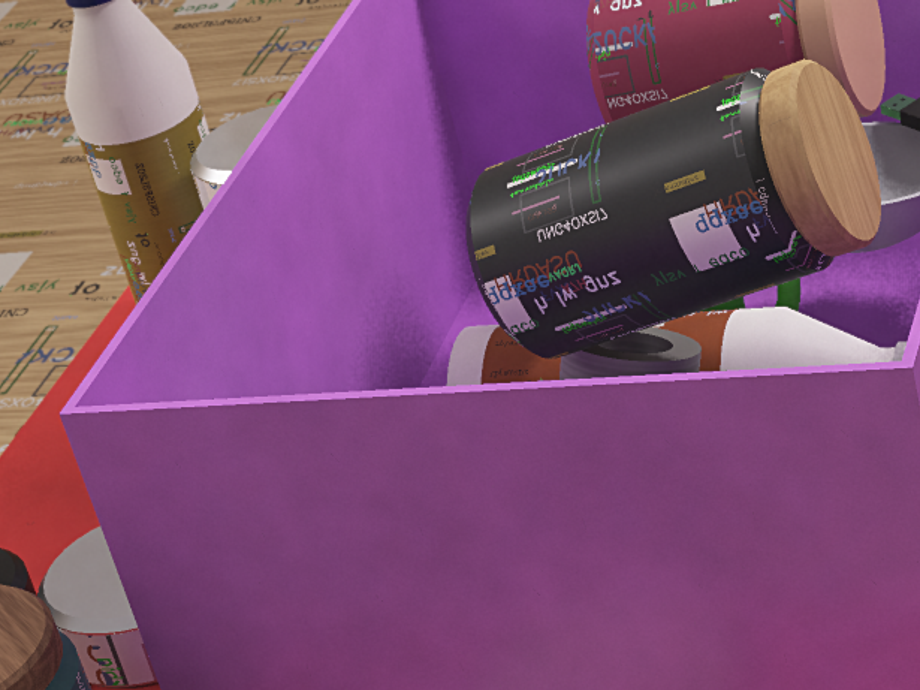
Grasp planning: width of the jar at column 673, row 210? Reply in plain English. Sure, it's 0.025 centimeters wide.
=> Roughly 7.5 centimeters. The 0.025 centimeters figure must have the wrong number or unit.
